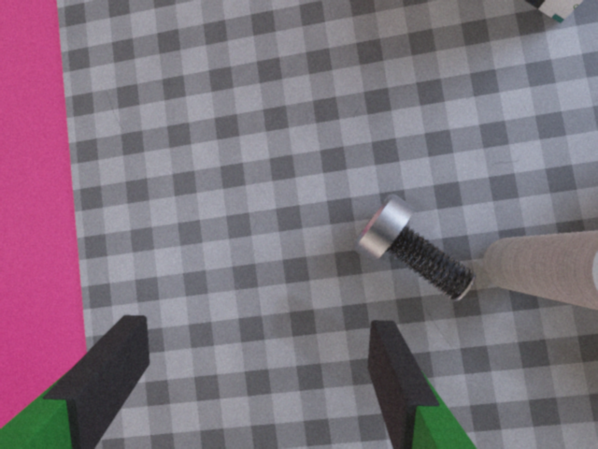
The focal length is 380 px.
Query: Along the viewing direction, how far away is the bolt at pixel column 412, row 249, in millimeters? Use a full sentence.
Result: The depth of the bolt at pixel column 412, row 249 is 161 millimetres.
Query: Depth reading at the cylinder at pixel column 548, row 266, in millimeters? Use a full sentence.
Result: The camera sees the cylinder at pixel column 548, row 266 at a depth of 122 millimetres.
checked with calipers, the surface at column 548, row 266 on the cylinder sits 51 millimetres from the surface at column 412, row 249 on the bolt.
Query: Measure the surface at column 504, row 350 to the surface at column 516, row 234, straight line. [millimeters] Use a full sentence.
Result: In the real scene, the surface at column 504, row 350 and the surface at column 516, row 234 are separated by 54 millimetres, point to point.
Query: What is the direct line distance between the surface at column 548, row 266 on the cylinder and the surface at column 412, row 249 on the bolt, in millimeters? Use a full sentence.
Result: Taking depth into account, the surface at column 548, row 266 on the cylinder and the surface at column 412, row 249 on the bolt are 51 millimetres apart.
